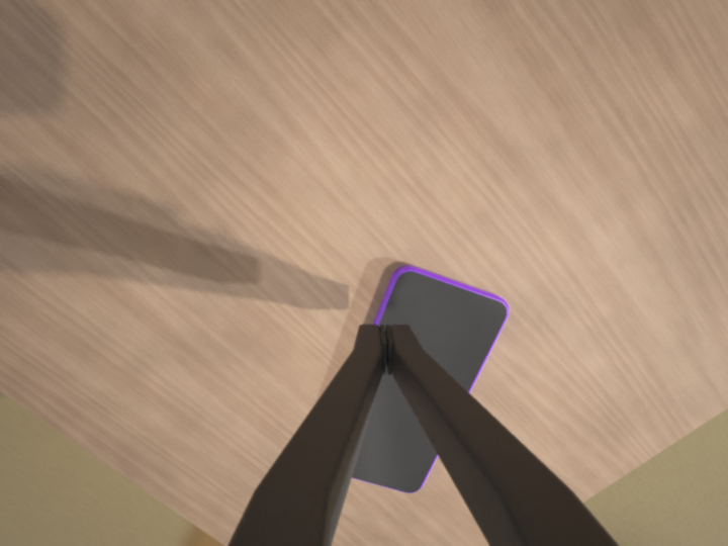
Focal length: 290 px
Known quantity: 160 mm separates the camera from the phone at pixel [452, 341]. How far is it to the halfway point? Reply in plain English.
It works out to 80 mm.

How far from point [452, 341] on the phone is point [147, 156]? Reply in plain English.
Straight line: 185 mm.

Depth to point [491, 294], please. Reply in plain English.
The depth is 155 mm.

